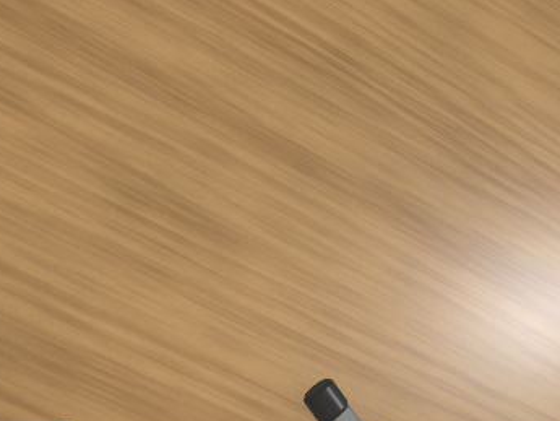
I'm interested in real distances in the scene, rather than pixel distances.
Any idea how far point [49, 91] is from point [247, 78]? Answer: Close to 2.2 inches.
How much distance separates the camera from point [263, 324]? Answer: Somewhere near 8.7 inches.
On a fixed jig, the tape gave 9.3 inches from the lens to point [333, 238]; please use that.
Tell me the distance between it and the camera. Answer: 9.3 inches from the camera.
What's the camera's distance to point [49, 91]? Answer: It's 8.5 inches away.
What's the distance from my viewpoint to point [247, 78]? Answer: Depth: 9.4 inches.
